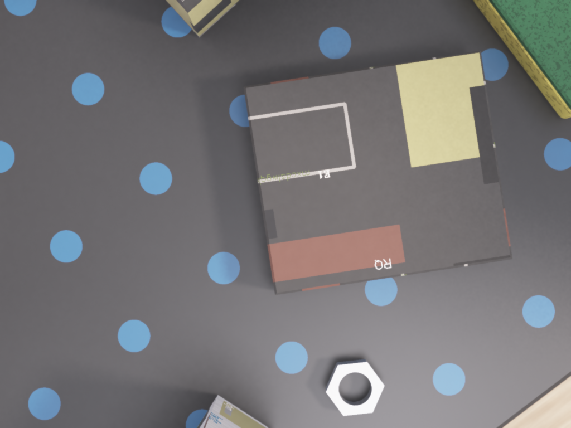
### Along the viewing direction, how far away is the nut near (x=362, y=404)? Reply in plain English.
0.452 m from the camera.

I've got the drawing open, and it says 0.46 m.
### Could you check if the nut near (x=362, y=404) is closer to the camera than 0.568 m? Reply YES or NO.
YES.

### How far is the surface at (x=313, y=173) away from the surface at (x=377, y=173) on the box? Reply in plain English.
Straight line: 0.024 m.

